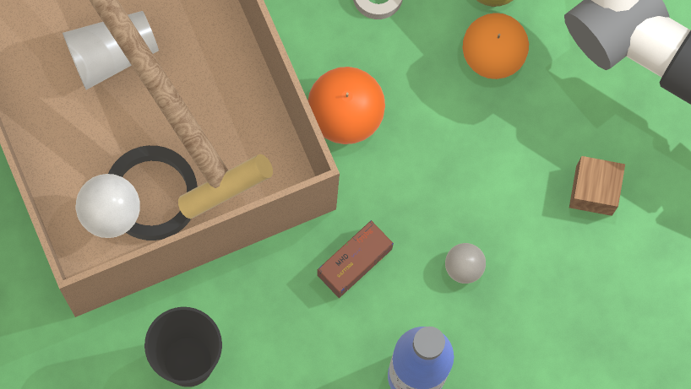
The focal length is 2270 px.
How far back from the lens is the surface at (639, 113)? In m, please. 2.5 m.
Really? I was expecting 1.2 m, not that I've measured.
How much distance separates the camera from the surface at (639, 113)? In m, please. 2.5 m.
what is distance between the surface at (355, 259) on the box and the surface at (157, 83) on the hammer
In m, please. 0.3 m.
